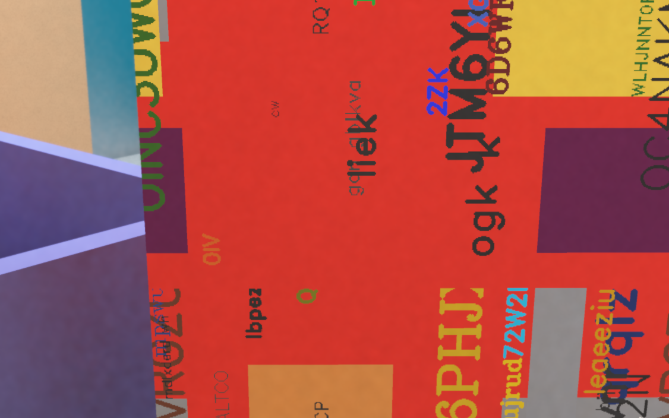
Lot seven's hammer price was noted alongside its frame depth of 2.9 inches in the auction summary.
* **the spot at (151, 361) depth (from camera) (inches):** 11.4
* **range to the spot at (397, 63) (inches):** 7.6
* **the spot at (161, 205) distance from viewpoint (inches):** 8
